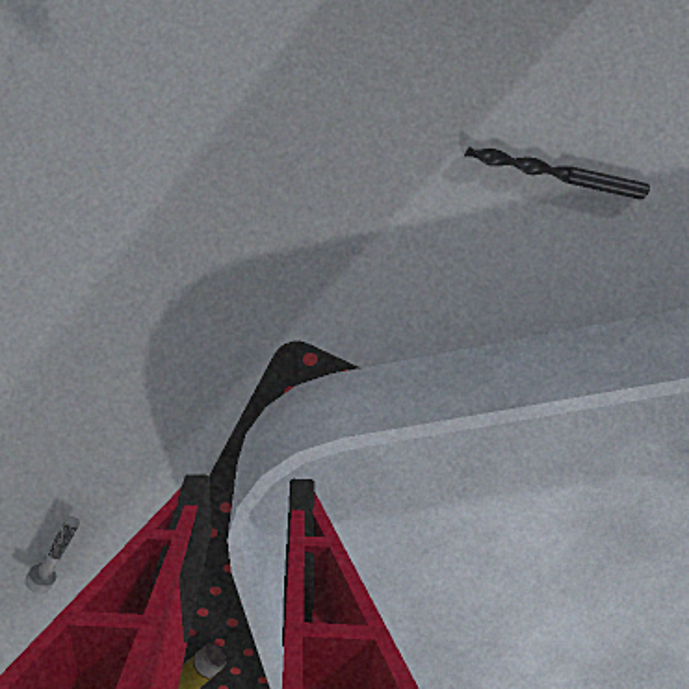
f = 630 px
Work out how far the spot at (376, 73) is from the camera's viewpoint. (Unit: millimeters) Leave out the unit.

189

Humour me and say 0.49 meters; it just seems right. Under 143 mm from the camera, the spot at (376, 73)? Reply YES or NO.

NO

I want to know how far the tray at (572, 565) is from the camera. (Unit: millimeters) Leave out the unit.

265

